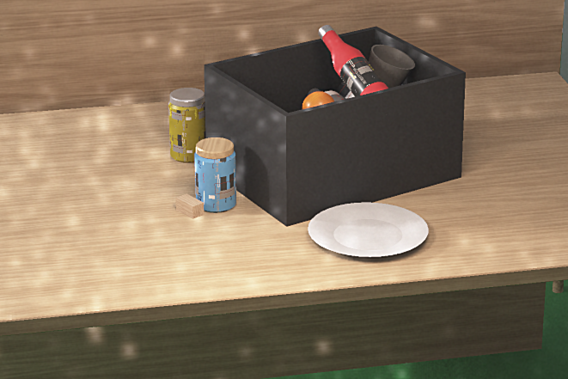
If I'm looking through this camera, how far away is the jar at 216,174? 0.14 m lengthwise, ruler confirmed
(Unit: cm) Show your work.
Actual size = 14.0 cm (given)
Opposite edges: (214, 137), (216, 212)
Apparent size = √((216 − 214)² + (212 − 137)²) = 75 px
Focal length ≈ 1740 px
Distance from the camera = focal length × actual size / apparent size = 1740 × 14.0 / 75 = 324.8 cm
